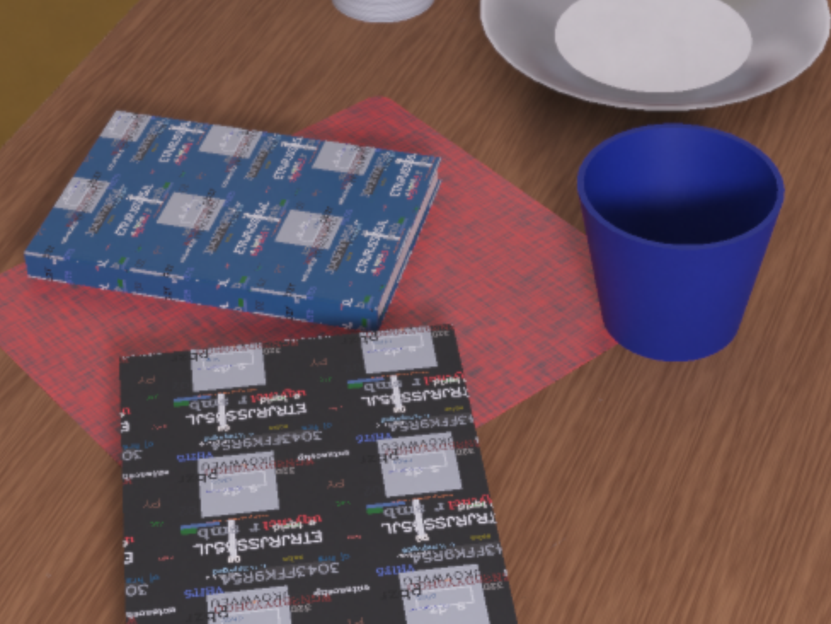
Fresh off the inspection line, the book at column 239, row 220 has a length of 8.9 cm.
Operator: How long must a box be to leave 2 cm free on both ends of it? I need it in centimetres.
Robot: It works out to 12.9 cm.
